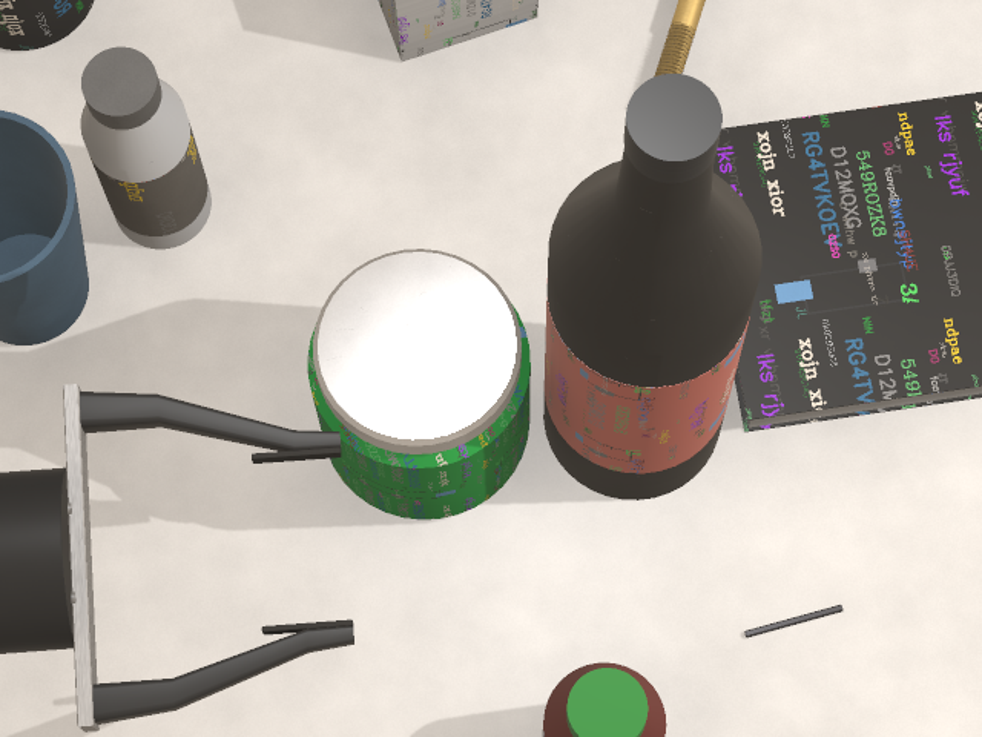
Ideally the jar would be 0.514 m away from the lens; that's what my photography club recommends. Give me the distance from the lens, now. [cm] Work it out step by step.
Real size: about 8.7 cm
Endpoints: (316, 410), (530, 357)
Size in pixels = sqrt((530 - 316)^2 + (410 - 357)^2) = 220 px
Focal length: about 2450 px
Depth = focal length * real size / size in pixels = 2450 * 8.7 / 220 = 96.9 cm
